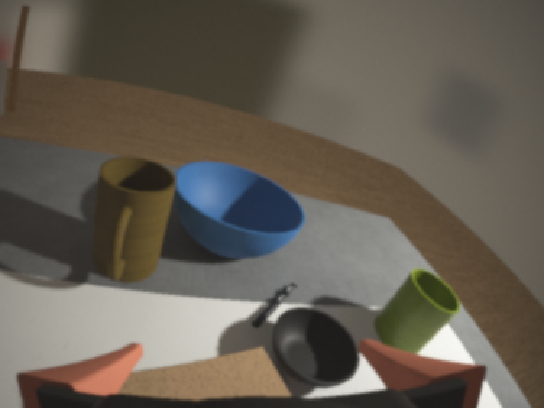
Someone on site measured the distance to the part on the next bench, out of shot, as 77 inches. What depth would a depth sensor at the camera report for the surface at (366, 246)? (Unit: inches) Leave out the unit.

21.2

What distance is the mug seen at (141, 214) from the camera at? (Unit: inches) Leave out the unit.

9.2

